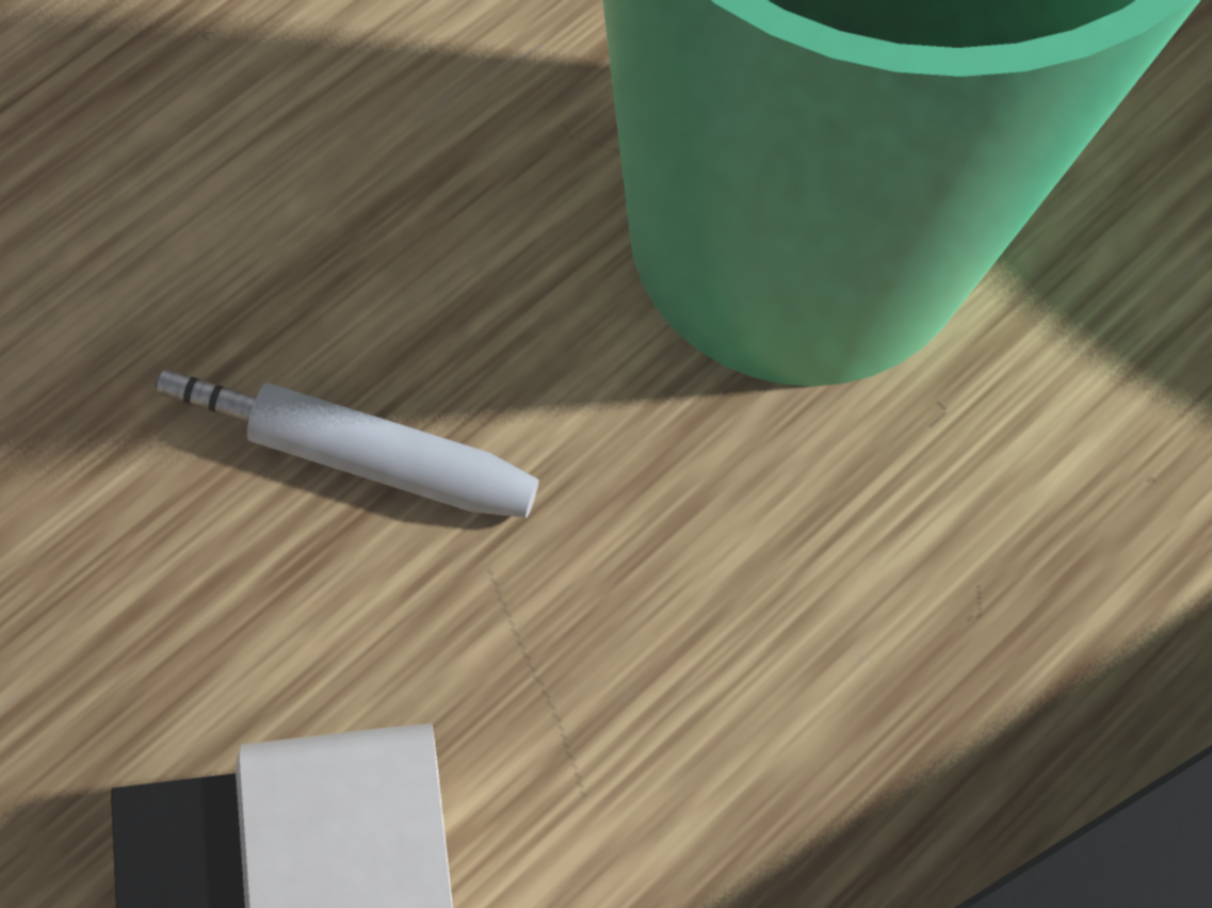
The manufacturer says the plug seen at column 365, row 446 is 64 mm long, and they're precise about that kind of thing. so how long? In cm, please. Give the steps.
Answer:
True size = 6.4 cm (your figure)
No estimate is needed, so the answer is 6.4 cm.
